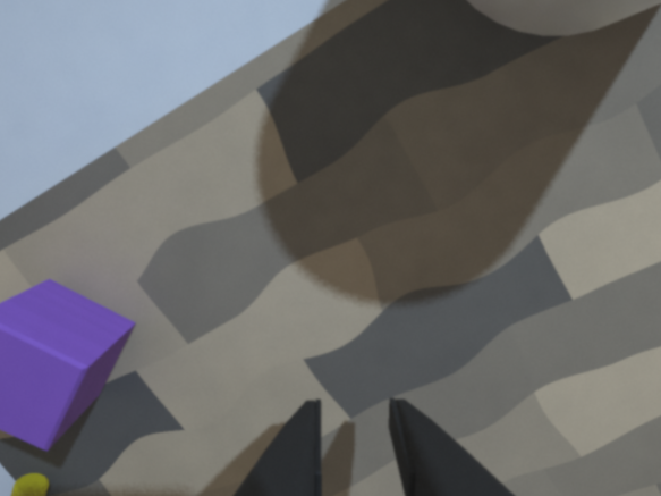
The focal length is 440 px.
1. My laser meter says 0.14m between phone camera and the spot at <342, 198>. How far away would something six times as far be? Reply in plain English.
It works out to 0.84m.
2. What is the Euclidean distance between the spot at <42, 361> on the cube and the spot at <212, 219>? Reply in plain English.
As the crow flies, the spot at <42, 361> on the cube to the spot at <212, 219> is 0.061m.
